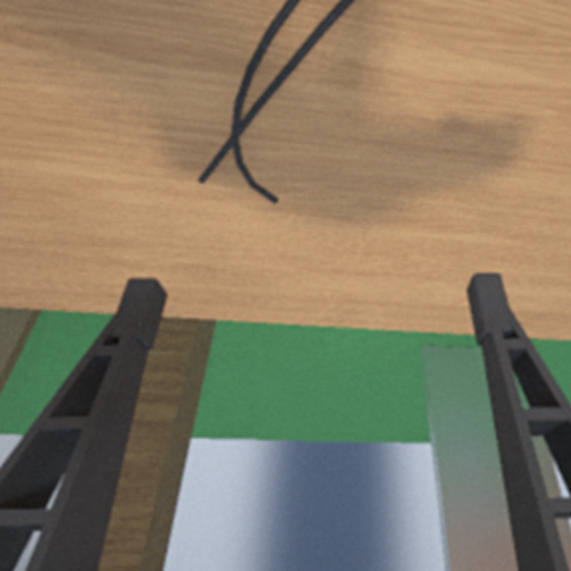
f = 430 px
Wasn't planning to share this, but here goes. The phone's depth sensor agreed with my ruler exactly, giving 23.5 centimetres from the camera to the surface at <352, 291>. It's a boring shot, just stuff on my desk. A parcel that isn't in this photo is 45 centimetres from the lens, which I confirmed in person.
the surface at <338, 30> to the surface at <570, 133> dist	8.9 centimetres
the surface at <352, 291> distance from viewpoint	23.5 centimetres
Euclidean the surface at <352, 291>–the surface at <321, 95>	12.5 centimetres
